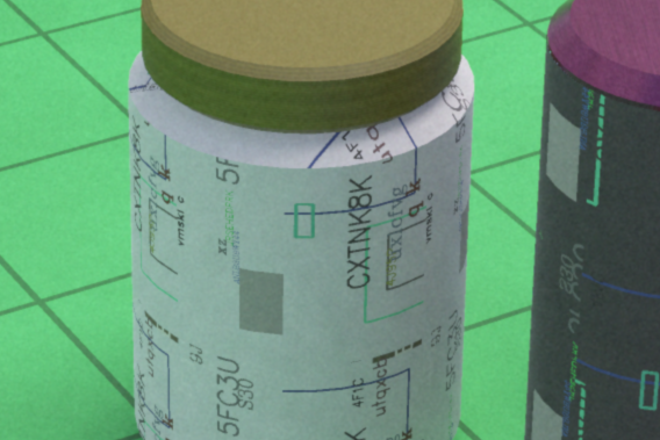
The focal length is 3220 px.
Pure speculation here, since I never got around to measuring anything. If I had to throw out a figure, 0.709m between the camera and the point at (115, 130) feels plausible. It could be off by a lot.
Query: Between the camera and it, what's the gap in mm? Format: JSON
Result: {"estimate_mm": 818}
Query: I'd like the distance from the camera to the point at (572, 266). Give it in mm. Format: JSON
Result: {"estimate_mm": 598}
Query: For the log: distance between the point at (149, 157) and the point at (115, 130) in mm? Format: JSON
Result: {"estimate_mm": 168}
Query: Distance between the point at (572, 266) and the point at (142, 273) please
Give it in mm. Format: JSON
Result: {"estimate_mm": 111}
